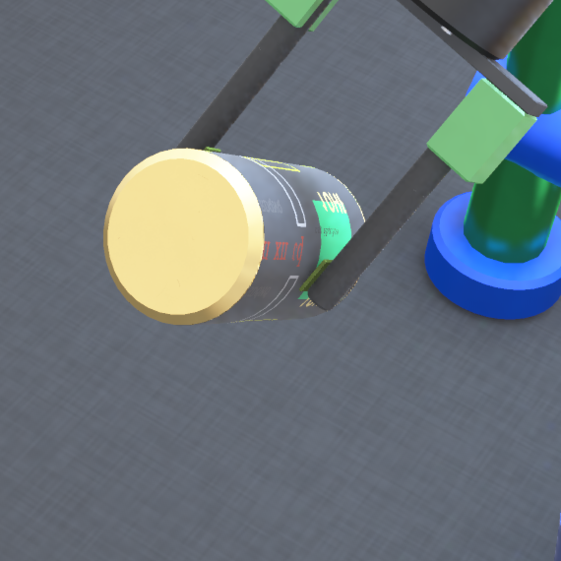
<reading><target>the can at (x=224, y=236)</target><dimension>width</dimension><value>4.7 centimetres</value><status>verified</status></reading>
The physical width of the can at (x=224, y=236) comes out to 4.7 centimetres.
